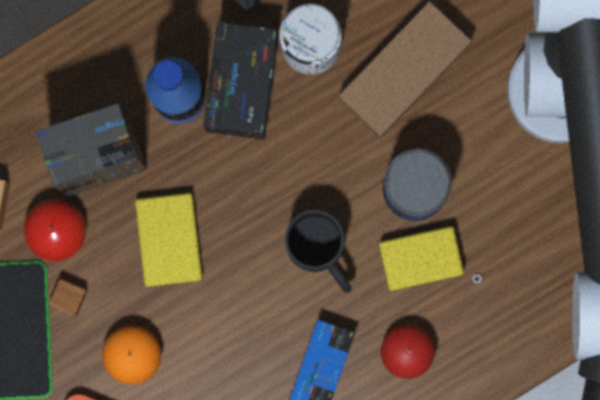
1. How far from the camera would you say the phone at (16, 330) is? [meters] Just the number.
3.02
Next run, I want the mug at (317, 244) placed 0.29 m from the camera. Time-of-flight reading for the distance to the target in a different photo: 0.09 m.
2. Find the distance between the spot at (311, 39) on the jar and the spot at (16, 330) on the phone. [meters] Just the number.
0.47
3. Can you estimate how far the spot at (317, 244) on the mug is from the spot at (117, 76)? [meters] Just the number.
0.3
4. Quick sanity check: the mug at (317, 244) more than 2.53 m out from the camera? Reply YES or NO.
YES.
